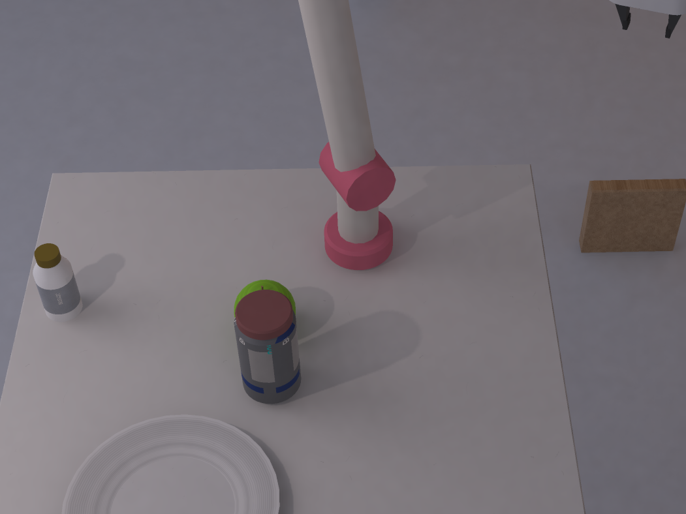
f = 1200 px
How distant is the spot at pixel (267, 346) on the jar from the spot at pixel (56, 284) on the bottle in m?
0.31 m
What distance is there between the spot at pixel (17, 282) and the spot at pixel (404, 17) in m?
1.35 m
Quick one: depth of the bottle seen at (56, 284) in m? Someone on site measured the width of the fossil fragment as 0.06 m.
1.48 m
